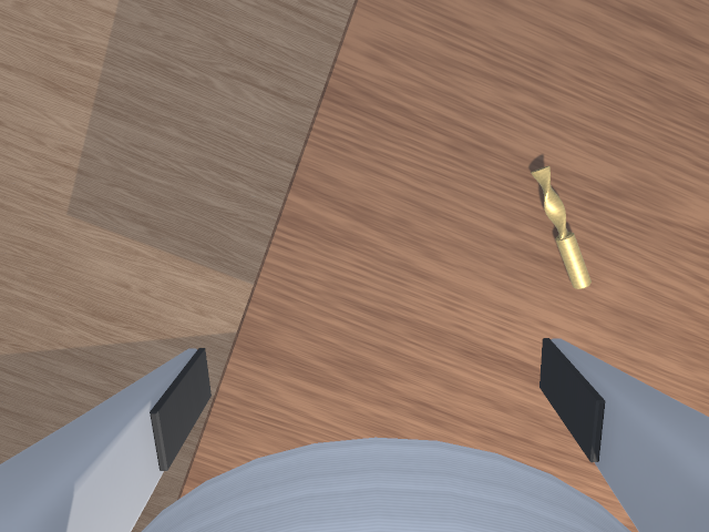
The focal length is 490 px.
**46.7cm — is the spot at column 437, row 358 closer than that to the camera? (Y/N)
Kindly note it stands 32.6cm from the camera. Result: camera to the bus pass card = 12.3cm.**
Y

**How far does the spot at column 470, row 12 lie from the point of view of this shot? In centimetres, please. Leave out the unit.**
27.3

